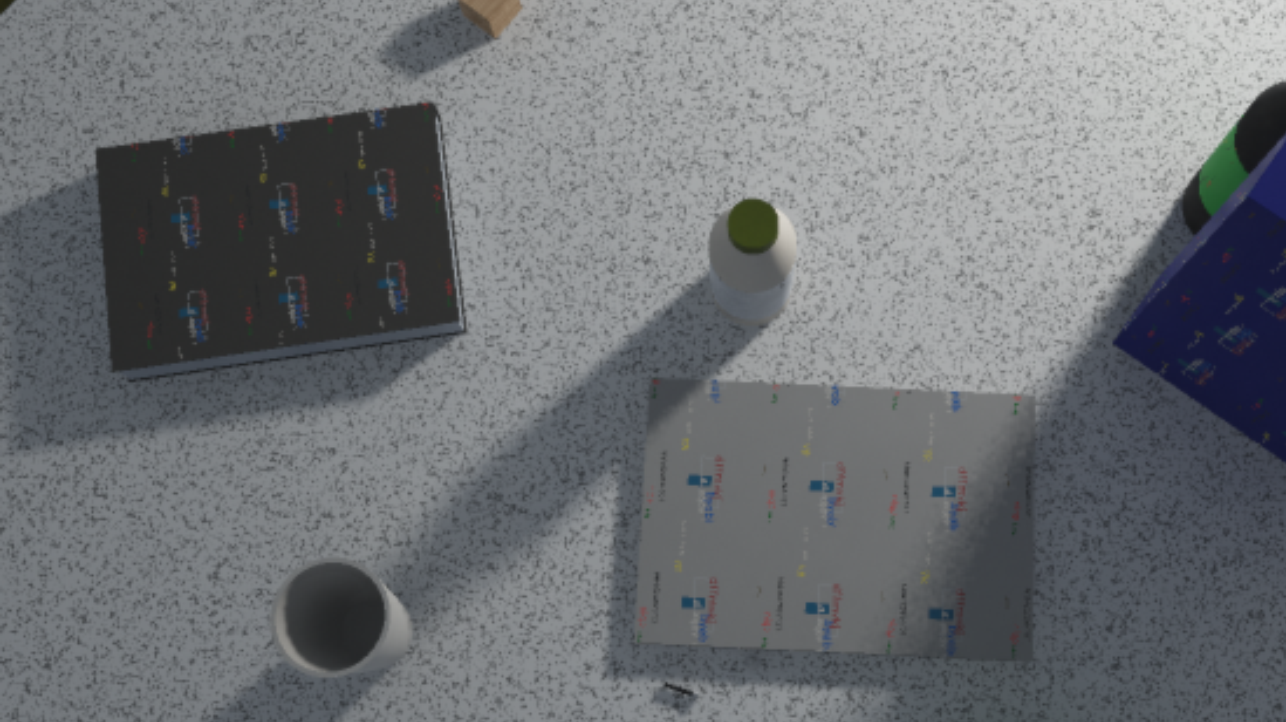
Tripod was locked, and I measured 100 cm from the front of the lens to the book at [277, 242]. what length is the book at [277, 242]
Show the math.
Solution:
Depth: about 100.0 cm (given)
Endpoints: (104, 266), (452, 217)
Size in the image = sqrt((452 - 104)^2 + (266 - 217)^2) = 351 px
Focal length: about 1600 px
Real size = depth * size in the image / focal length = 100.0 * 351 / 1600 = 21.9 cm
